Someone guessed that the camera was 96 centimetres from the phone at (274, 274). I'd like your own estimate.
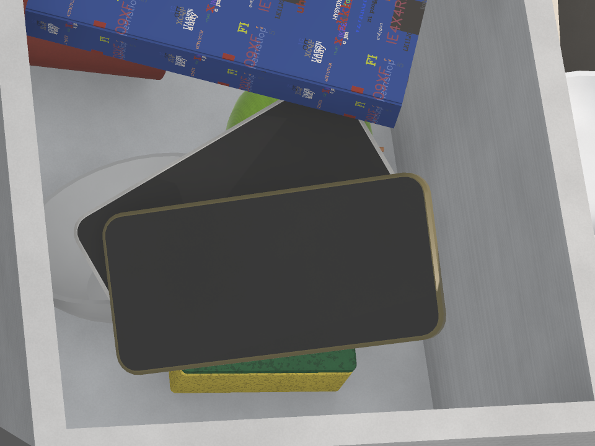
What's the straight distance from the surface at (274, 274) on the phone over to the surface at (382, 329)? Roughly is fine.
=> ~6 centimetres
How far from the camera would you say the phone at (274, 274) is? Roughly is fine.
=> Roughly 122 centimetres.
